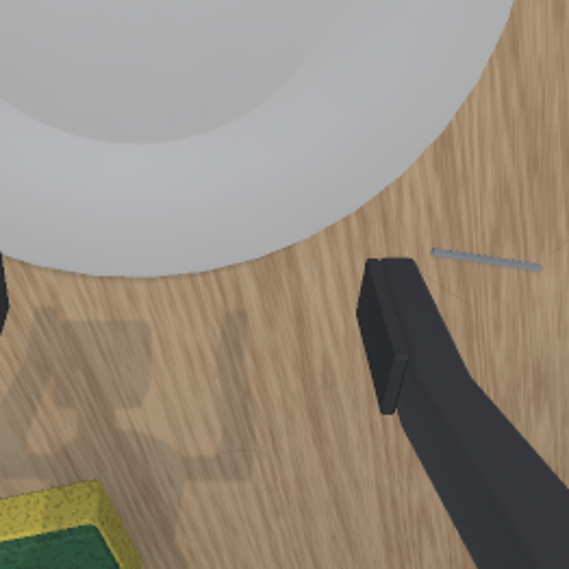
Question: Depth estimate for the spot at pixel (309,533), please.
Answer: 40.6 centimetres or so.

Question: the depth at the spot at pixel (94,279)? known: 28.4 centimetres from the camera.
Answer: Based on your figure, 28.4 centimetres.

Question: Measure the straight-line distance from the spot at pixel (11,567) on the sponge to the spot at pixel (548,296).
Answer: It comes to 25.9 centimetres.

